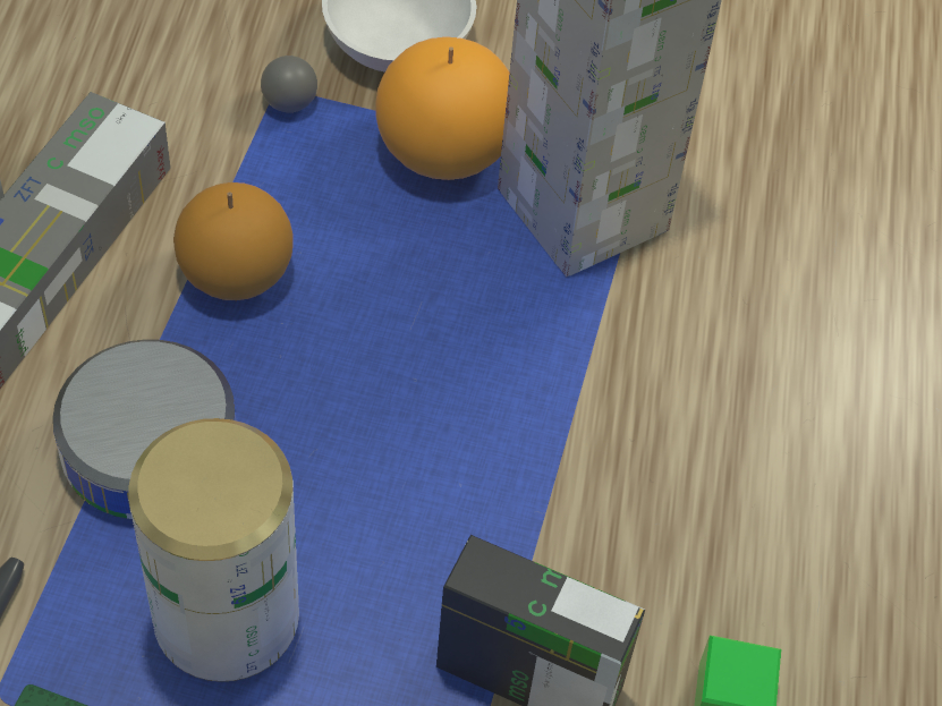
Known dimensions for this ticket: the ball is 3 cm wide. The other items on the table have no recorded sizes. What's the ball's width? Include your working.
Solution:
True size ≈ 3.0 cm (from the question)
No estimate is needed, so the answer is 3.0 cm.
